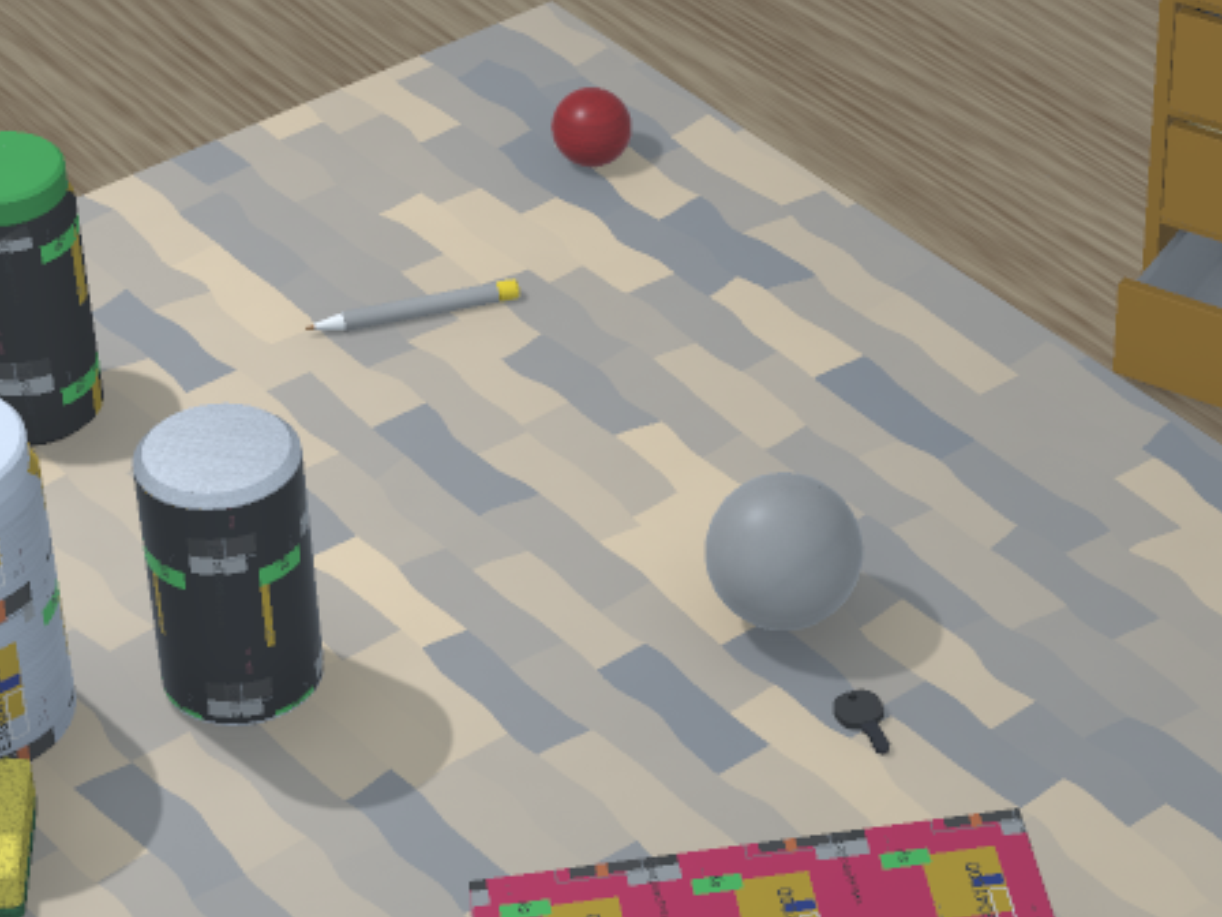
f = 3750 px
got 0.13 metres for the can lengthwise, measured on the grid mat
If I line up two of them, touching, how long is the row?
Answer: It works out to 0.26 metres.
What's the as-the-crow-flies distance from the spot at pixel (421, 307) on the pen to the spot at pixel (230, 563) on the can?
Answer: Taking depth into account, the spot at pixel (421, 307) on the pen and the spot at pixel (230, 563) on the can are 0.29 metres apart.
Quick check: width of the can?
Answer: Width-wise, the can comes in at 0.06 metres.
